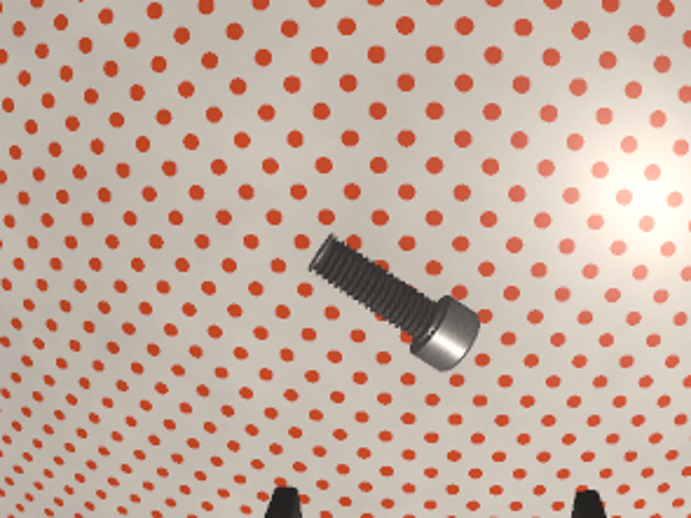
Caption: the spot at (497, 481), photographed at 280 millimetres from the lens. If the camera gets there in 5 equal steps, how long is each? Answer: 56 millimetres.
